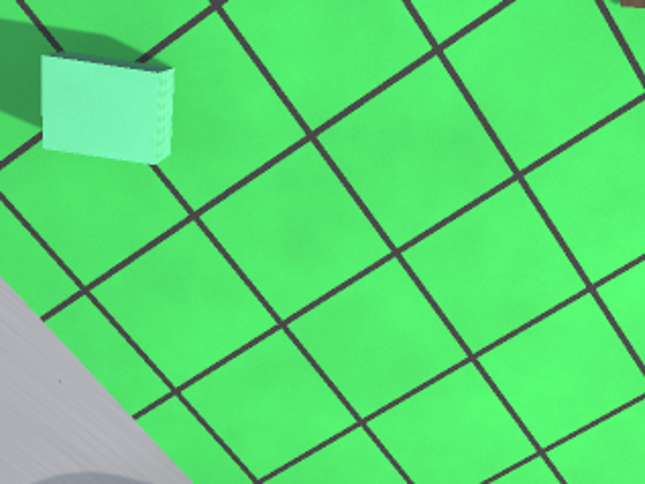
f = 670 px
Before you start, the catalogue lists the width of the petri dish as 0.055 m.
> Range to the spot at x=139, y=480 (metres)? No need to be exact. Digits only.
0.27
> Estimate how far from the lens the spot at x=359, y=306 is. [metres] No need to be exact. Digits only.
0.23
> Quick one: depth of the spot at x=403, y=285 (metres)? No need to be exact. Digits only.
0.23
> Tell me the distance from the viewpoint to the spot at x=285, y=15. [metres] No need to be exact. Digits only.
0.2
